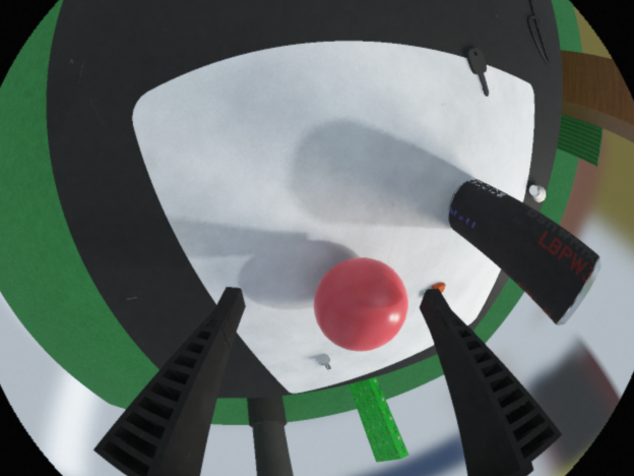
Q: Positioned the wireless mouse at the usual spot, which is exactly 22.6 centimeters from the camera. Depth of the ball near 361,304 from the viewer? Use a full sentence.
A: The z-distance from the camera to the ball near 361,304 is 11.4 centimeters.
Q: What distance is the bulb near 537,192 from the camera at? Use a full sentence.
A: Along the camera's viewing axis, the bulb near 537,192 is 16.9 centimeters out.
